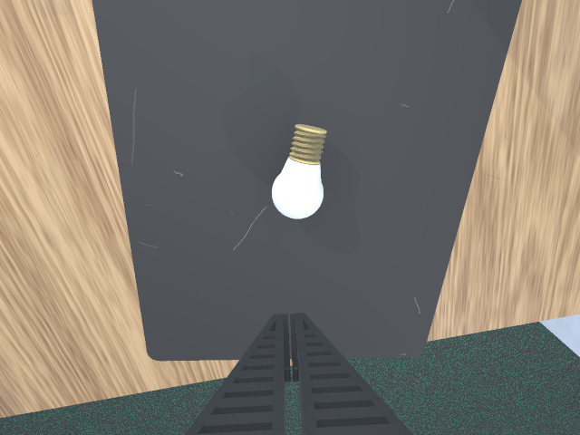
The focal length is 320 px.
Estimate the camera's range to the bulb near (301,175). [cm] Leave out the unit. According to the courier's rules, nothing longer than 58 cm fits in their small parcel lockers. 16.1
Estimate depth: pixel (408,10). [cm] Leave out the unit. 15.7
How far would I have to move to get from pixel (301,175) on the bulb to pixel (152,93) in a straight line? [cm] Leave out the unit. 8.6
